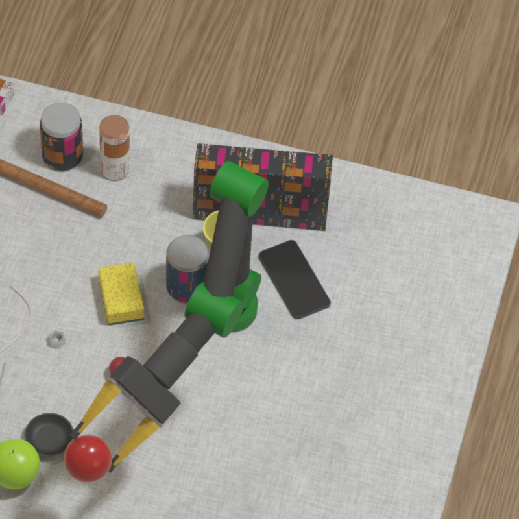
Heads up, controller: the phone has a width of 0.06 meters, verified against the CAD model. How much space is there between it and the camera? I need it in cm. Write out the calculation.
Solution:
True span ≈ 6.0 cm (given)
Edge pixels: (277, 289), (311, 269)
Apparent span = √((311 − 277)² + (289 − 269)²) = 39 px
Focal length ≈ 2420 px
Depth = focal length × true span ÷ apparent span = 2420 × 6.0 ÷ 39 = 372.3 cm
